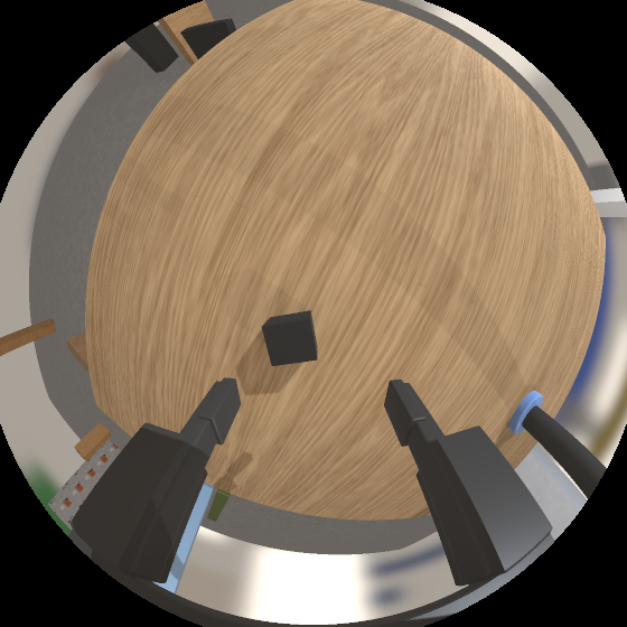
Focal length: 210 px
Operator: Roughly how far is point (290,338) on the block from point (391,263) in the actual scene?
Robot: 10.5 cm
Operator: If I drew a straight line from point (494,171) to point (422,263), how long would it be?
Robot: Somewhere around 17.4 cm.
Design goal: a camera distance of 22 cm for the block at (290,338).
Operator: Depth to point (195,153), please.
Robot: Roughly 14 cm from the viewpoint.
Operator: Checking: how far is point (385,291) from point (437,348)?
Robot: Close to 8.4 cm.
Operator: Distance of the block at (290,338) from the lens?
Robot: Somewhere near 14.8 cm.
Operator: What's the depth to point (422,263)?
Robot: It's roughly 16.4 cm from the lens.
